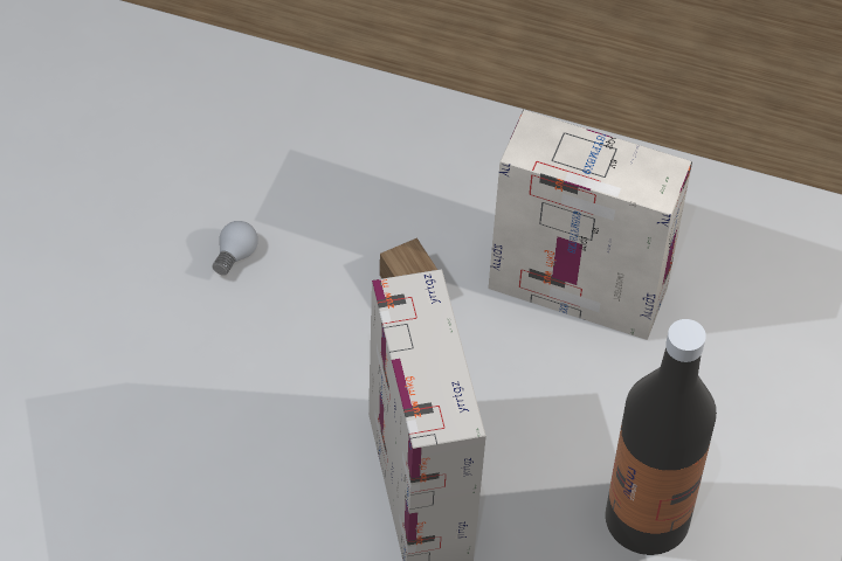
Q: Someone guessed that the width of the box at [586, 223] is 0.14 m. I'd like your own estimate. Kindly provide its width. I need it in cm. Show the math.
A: Depth ≈ 227.2 cm
Edges: (497, 197), (674, 252)
Span in pixels = √((674 − 497)² + (252 − 197)²) = 185 px
Focal length ≈ 2520 px
Real span = depth × span in pixels / focal length = 227.2 × 185 / 2520 = 16.7 cm
